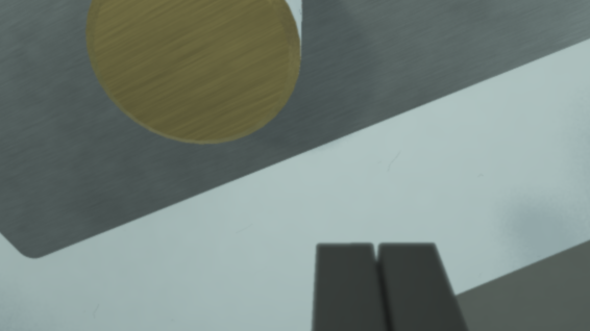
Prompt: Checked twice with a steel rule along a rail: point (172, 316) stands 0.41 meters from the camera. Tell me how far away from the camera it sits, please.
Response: 0.41 meters.

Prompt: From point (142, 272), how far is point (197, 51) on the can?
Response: 0.238 meters.

